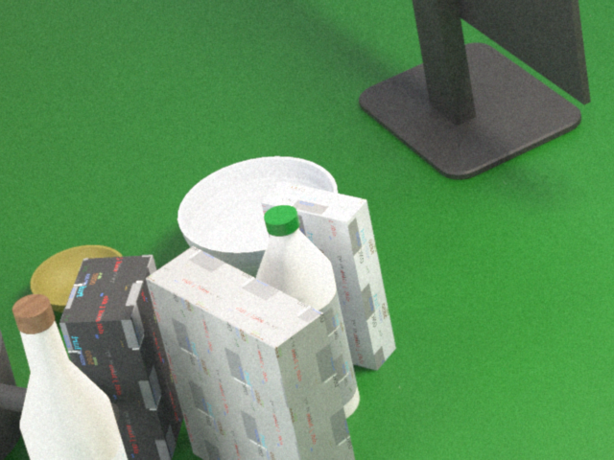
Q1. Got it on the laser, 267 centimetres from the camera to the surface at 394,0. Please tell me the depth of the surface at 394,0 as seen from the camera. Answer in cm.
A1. 267cm.

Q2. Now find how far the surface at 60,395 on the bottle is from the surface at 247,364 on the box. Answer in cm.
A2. 17cm.

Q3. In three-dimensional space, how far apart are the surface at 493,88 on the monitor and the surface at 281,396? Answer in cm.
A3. 69cm.

